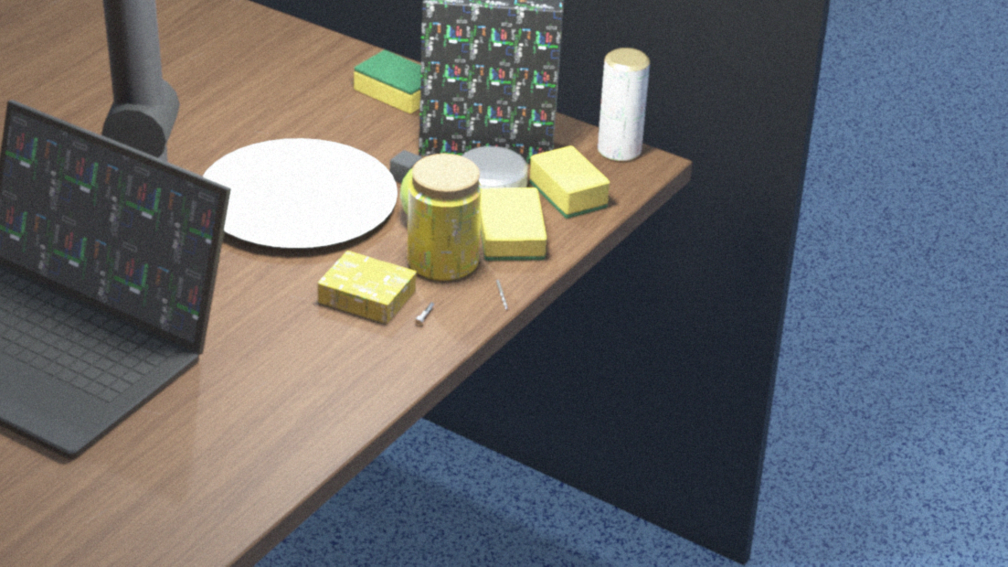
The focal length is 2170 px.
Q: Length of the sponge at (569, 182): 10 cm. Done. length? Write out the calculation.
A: Physical size ≈ 10.0 cm, as given
So the length is 10.0 cm.
